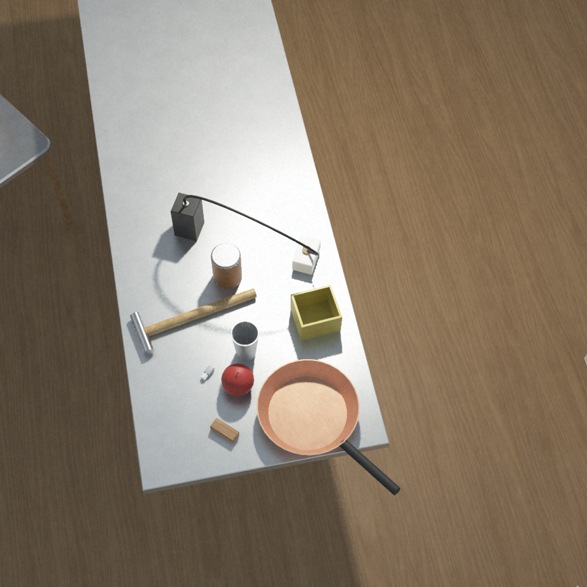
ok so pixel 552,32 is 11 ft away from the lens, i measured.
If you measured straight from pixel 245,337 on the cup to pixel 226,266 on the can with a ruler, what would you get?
Approx. 0.5 ft.
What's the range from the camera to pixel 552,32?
11 ft.
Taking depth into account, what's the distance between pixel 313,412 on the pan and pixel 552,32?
Approx. 6.6 ft.
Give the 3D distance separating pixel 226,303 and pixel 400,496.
Approx. 2.7 ft.
